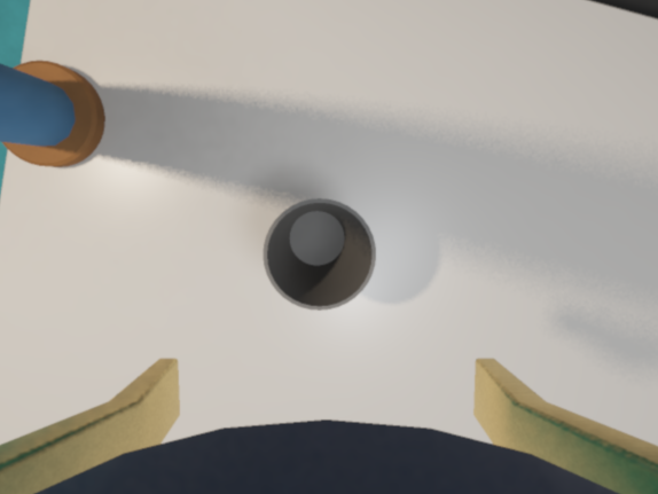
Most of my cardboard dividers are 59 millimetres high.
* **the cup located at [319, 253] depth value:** 436 millimetres
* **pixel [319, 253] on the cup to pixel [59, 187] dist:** 248 millimetres
